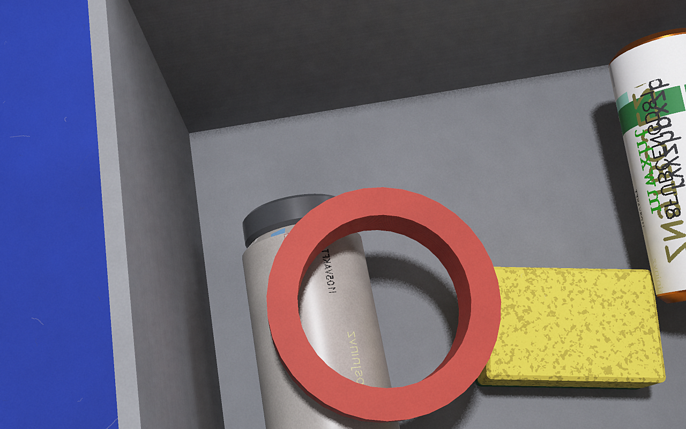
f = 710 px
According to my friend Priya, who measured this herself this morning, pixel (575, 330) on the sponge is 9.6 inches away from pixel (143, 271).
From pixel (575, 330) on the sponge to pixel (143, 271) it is 9.6 inches.
